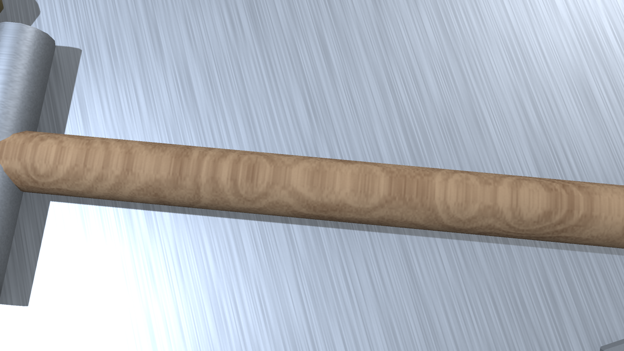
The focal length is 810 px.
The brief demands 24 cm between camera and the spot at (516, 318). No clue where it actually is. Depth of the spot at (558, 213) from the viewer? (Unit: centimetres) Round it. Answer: roughly 31 cm
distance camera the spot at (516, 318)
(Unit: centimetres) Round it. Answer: roughly 32 cm
